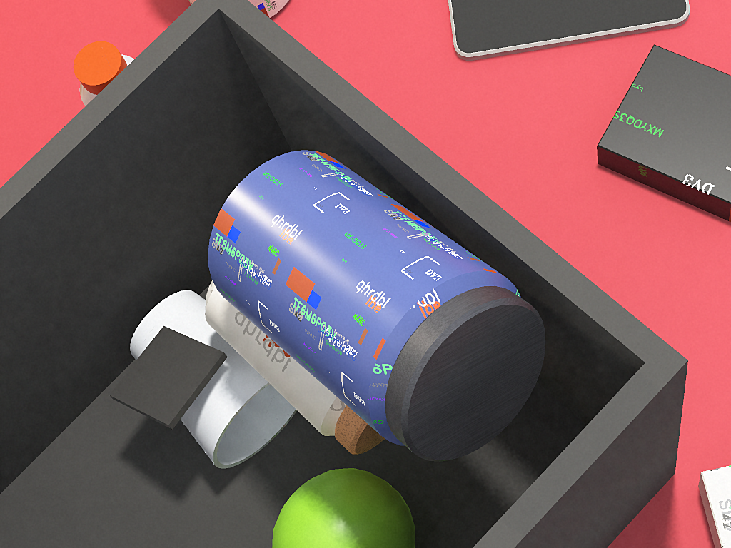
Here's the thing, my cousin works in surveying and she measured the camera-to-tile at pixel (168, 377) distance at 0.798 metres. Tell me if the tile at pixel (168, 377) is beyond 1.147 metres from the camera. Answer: No
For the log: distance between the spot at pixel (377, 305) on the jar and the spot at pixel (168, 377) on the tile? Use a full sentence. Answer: In the real scene, the spot at pixel (377, 305) on the jar and the spot at pixel (168, 377) on the tile are separated by 0.225 metres, point to point.
